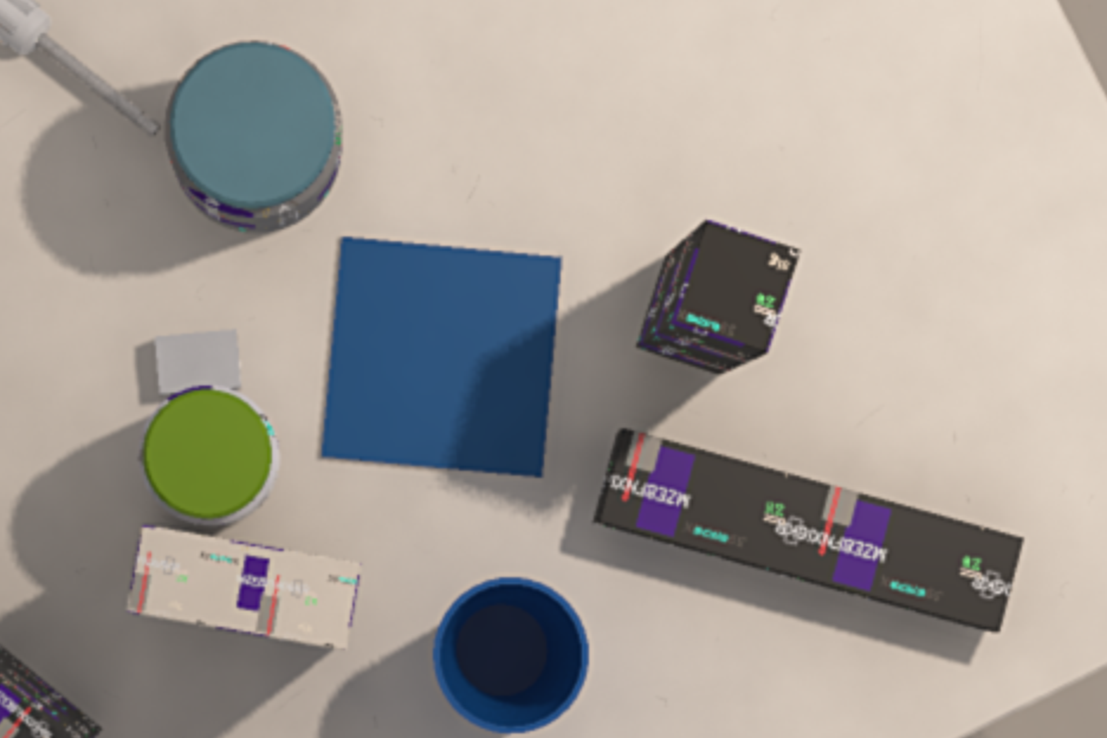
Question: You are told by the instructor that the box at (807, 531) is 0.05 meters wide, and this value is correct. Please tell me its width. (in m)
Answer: 0.05 meters

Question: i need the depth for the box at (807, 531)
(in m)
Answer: About 1.93 meters

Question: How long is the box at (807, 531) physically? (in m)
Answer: About 0.21 meters

